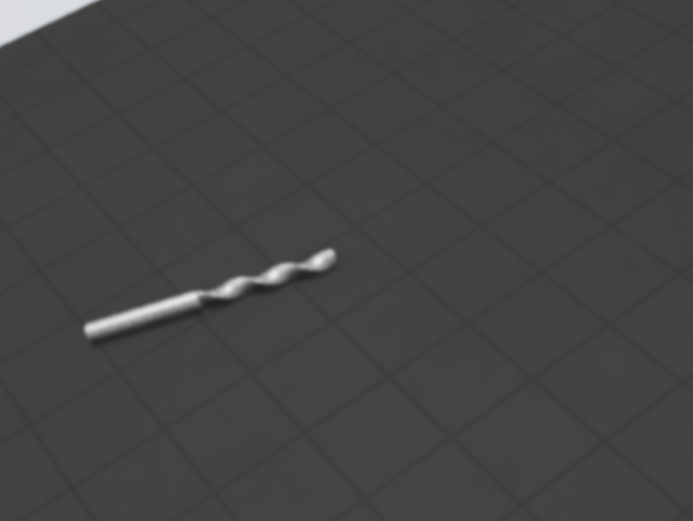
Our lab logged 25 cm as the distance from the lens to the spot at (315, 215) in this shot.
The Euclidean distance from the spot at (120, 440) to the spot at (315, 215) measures 6.7 cm.
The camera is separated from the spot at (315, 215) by 25 cm.
